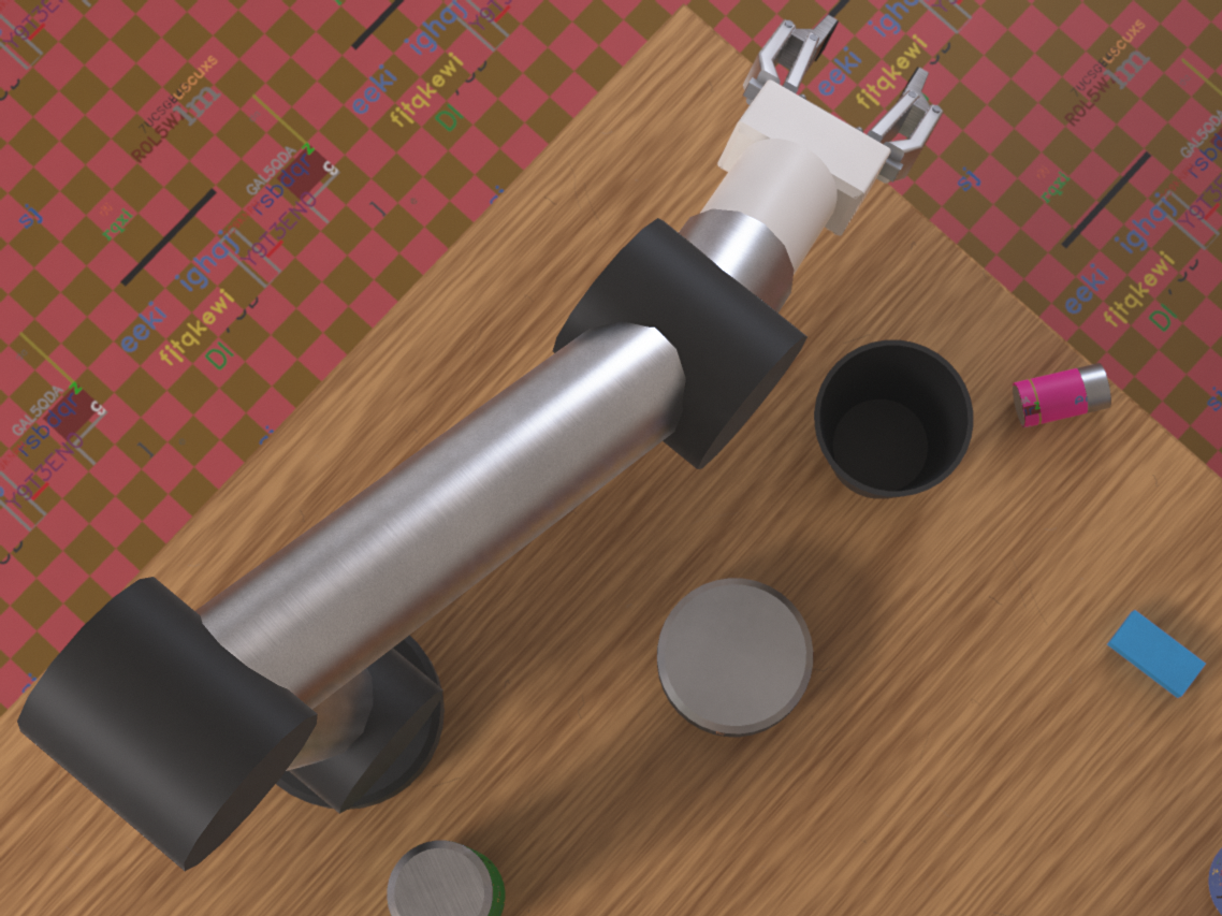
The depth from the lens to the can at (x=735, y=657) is 1.54 m.
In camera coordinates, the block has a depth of 1.56 m.
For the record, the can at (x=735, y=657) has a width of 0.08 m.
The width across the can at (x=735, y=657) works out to 0.08 m.
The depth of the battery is 1.5 m.
